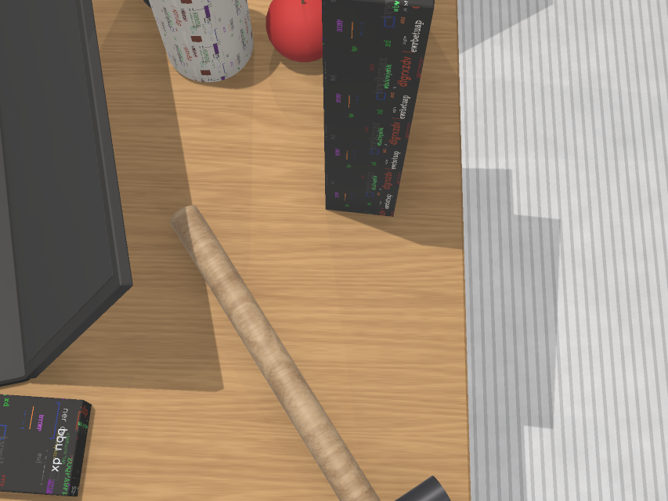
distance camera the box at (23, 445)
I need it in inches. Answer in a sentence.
The distance between the lens and the box at (23, 445) is 24.9 inches.

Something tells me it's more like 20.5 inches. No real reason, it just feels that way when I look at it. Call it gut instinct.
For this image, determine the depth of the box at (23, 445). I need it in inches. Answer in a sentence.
Relative to the camera, the box at (23, 445) sits at a depth of 24.9 inches.

